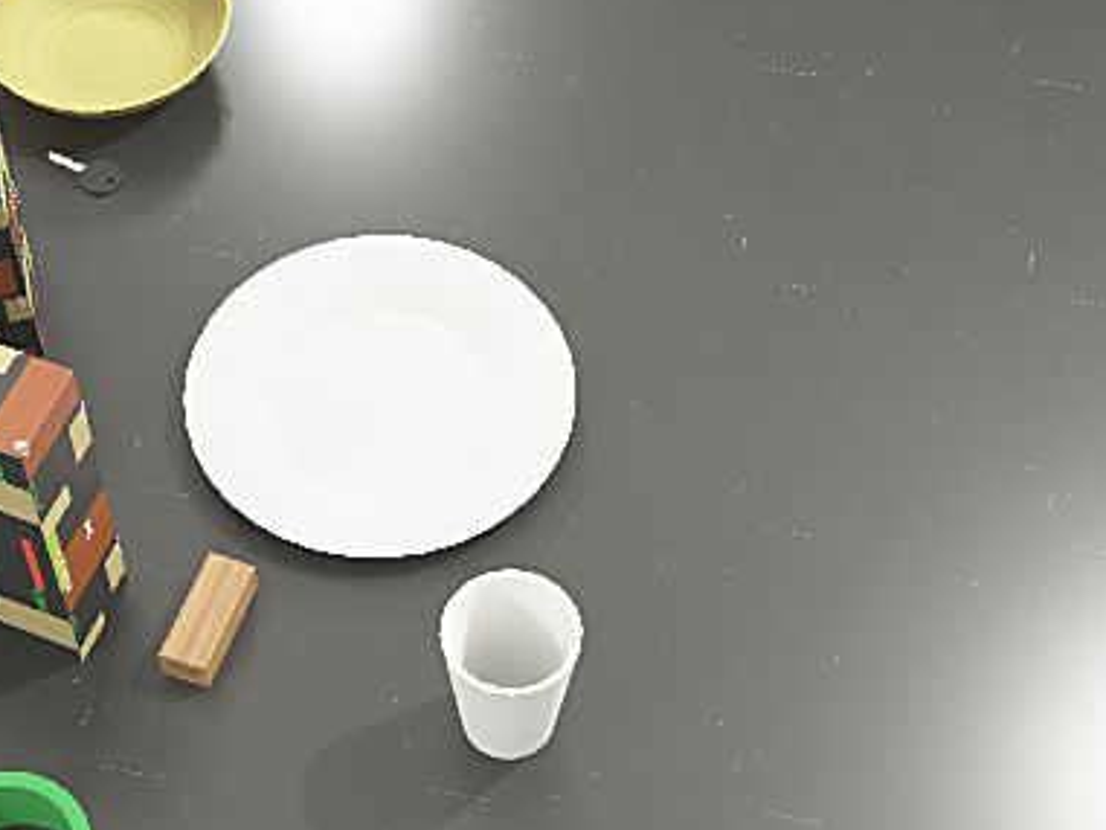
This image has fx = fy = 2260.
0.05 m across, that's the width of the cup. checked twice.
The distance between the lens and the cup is 0.93 m.
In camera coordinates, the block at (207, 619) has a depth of 0.94 m.
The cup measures 0.05 m across.
